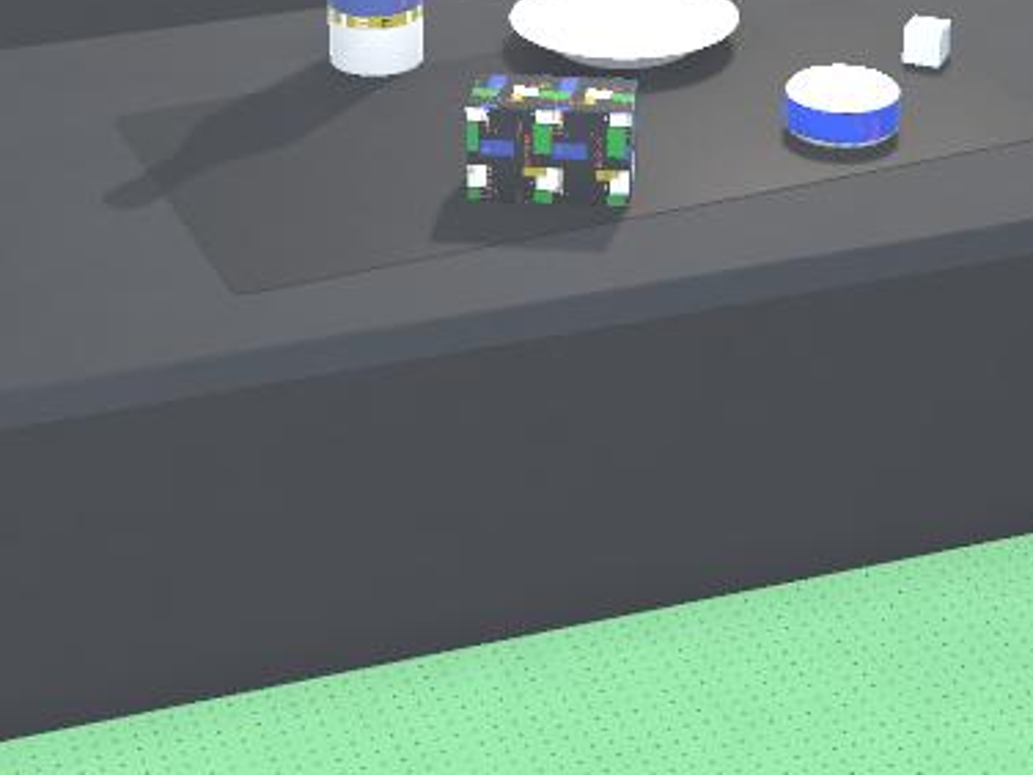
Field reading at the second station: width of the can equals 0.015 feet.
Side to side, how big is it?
I think there's been a mix-up: it looks like 0.3 feet, not 0.015 feet.
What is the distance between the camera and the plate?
7 feet
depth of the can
6.2 feet
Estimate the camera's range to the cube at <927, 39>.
6.7 feet
